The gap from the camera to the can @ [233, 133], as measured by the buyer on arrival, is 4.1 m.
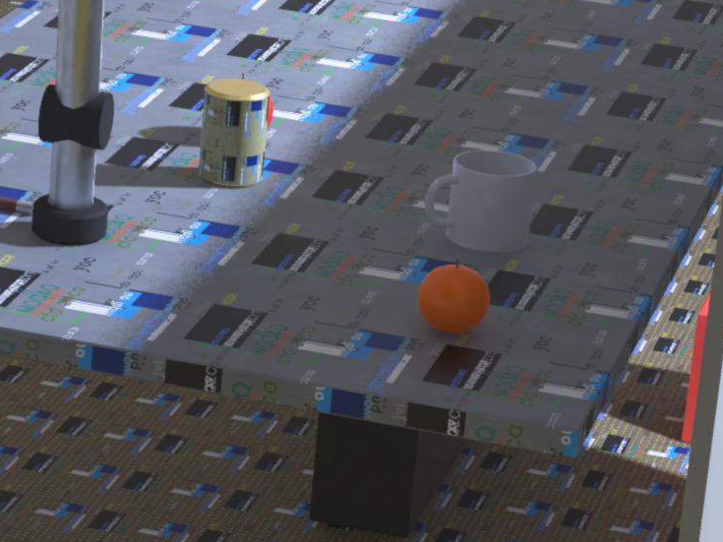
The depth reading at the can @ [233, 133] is 4.1 m.
